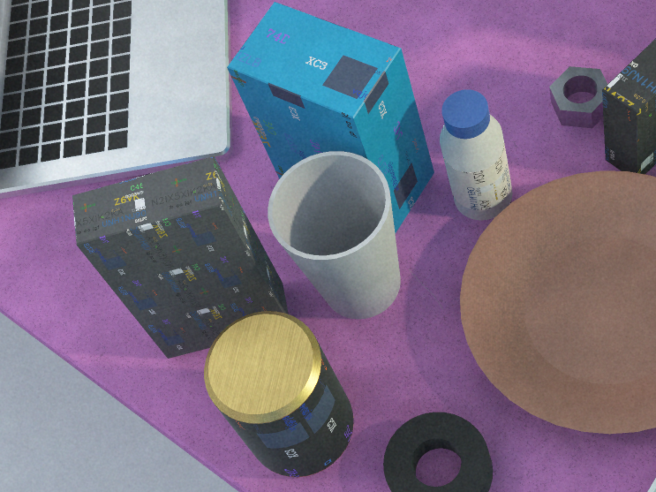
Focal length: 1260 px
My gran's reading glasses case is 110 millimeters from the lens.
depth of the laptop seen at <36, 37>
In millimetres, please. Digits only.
1067

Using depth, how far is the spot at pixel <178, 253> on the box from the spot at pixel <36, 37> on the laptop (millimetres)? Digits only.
368

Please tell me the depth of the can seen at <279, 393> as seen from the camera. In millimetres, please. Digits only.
754

